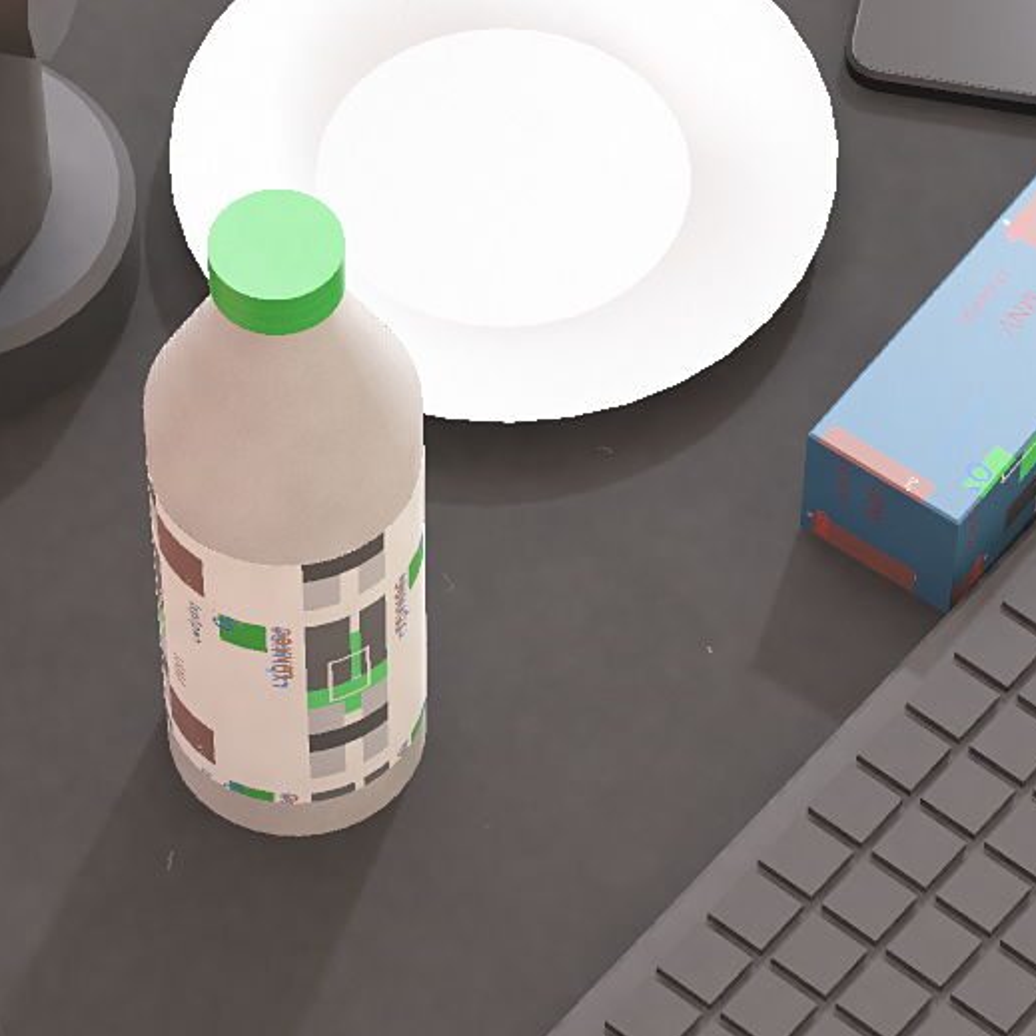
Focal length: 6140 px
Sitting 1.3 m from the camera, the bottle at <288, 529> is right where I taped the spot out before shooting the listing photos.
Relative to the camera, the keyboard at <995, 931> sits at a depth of 1.4 m.
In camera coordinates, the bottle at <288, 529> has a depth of 1.3 m.
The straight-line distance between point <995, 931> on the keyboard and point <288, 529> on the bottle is 0.2 m.
